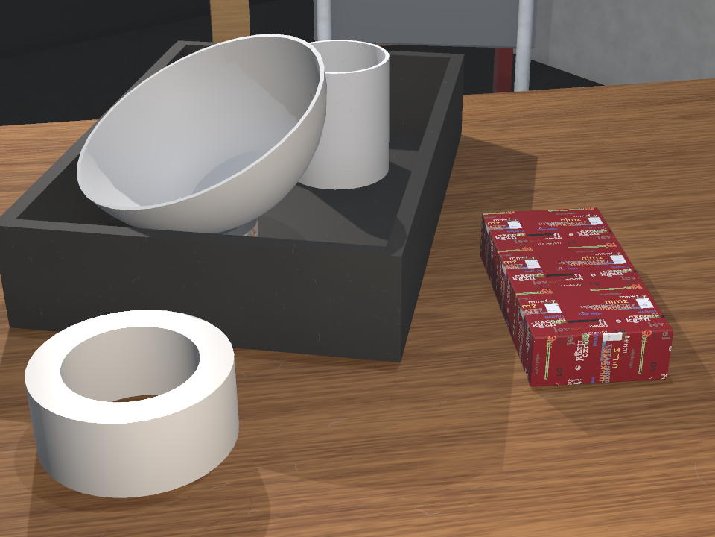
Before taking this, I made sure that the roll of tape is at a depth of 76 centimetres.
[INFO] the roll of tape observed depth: 76 centimetres.
